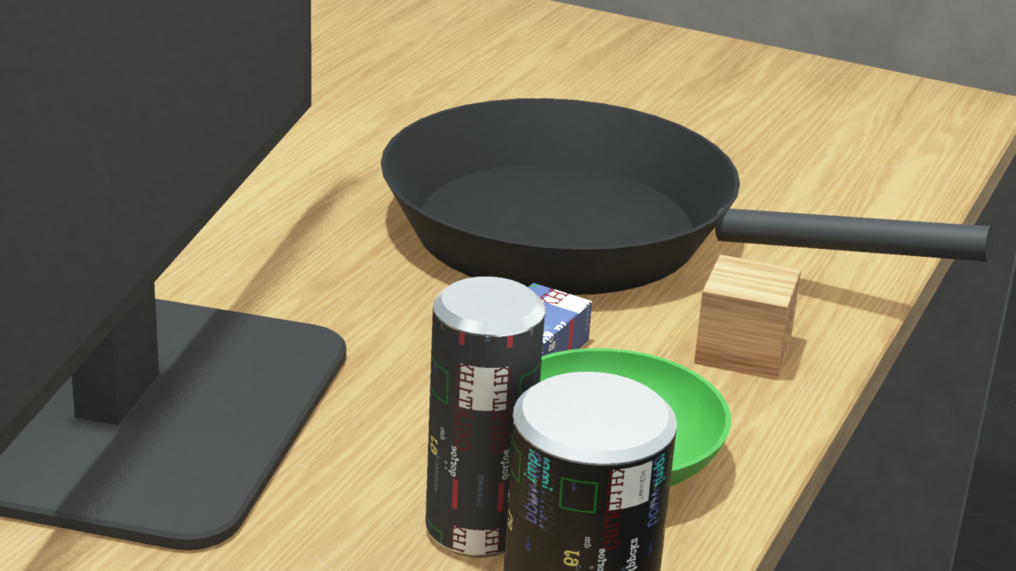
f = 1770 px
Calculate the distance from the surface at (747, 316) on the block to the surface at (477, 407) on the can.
25.3cm.
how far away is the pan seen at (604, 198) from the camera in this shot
124cm.
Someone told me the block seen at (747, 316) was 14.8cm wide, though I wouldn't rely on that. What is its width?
5.4cm.
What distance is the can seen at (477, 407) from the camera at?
83.2cm.
